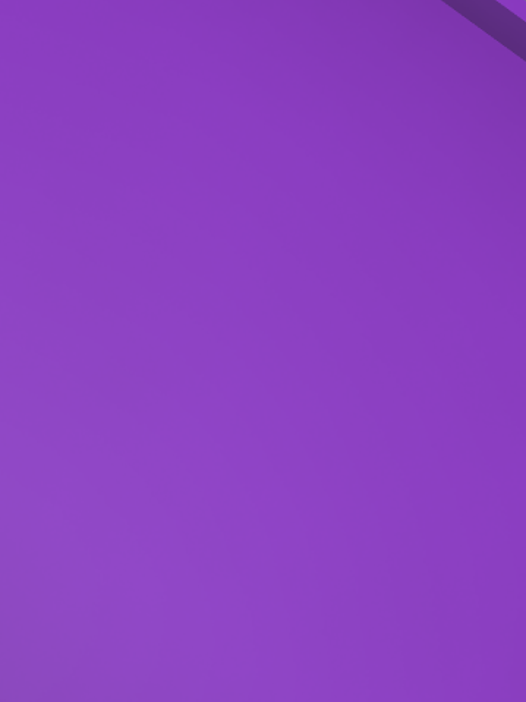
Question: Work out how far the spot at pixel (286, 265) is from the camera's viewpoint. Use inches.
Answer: 16.5 inches.

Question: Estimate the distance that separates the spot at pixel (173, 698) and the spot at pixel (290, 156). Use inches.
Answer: 4 inches.

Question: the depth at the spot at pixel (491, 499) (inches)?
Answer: 16.3 inches.

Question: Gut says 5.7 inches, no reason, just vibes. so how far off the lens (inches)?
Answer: 16.3 inches.

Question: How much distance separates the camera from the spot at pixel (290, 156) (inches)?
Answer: 16.5 inches.

